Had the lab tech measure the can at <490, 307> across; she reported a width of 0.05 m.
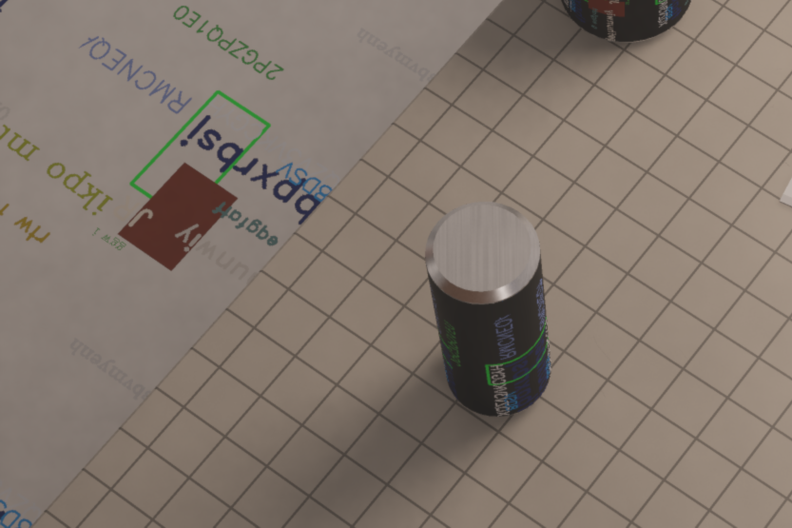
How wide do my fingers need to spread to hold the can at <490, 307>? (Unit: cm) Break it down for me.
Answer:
Physical span: about 5.0 cm (as stated)
There's nothing to calculate: the width is 5.0 cm.
